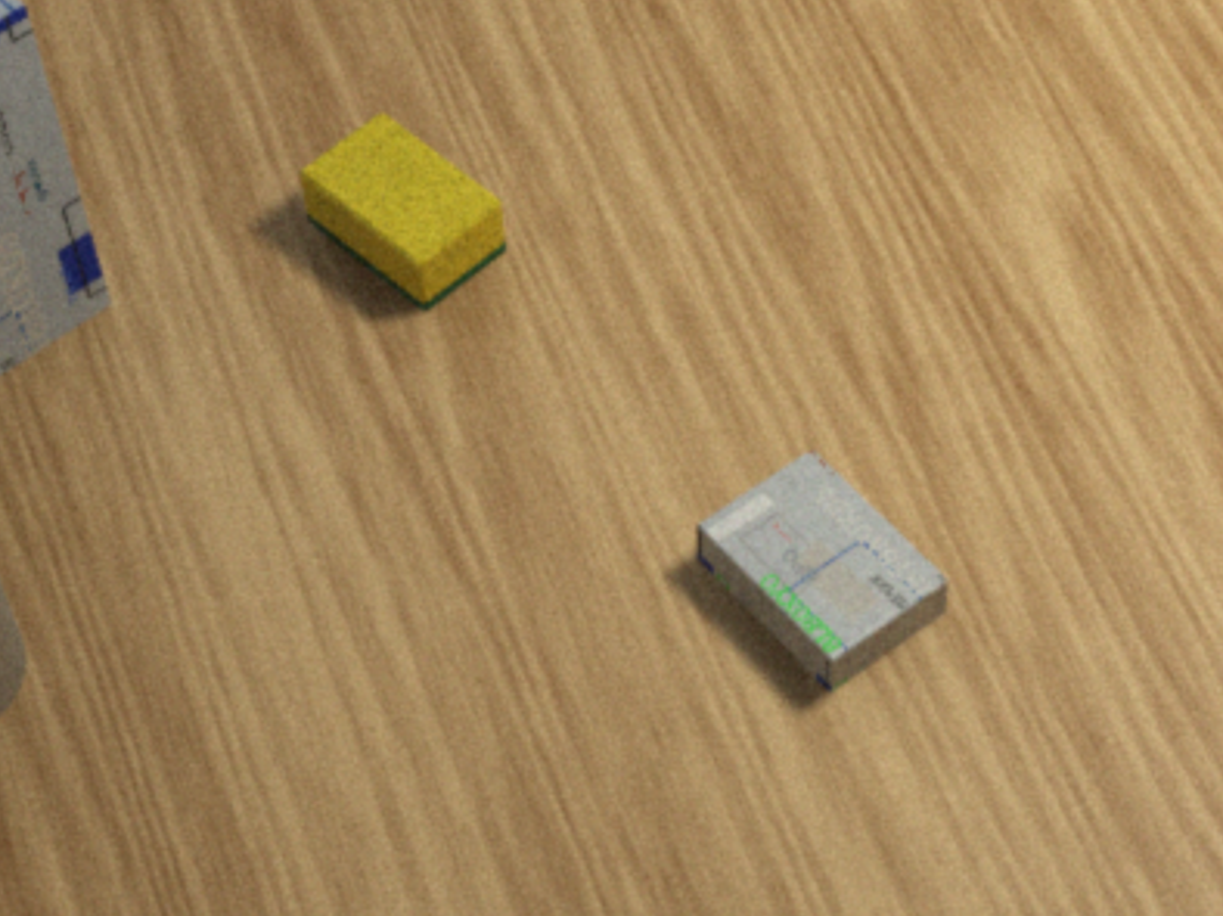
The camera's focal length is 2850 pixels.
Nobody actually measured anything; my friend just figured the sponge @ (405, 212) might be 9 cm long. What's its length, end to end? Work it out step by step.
Distance ≈ 138.4 cm
Opposite edges: (330, 153), (477, 268)
Size in pixels = √((477 − 330)² + (268 − 153)²) = 187 px
Real size = distance × size in pixels / focal length = 138.4 × 187 / 2850 = 9.1 cm
